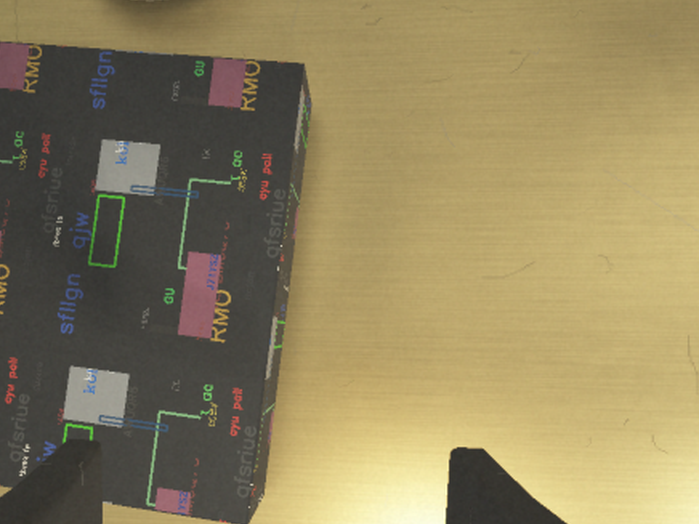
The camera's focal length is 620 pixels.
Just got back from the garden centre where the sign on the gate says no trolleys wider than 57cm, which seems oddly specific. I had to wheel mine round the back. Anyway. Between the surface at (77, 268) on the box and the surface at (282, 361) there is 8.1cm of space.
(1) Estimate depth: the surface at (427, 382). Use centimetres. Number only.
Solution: 22.8
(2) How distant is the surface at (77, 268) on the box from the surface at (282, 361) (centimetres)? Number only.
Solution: 8.1
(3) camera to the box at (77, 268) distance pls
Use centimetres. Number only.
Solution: 19.5
